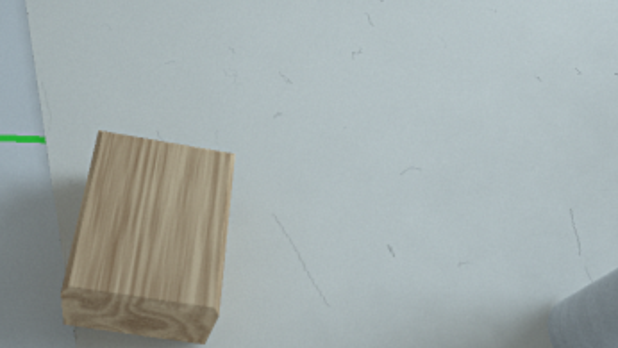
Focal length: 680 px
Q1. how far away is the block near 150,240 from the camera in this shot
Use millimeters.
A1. About 155 millimeters

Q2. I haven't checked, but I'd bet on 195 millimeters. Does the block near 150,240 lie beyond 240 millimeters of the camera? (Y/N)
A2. N

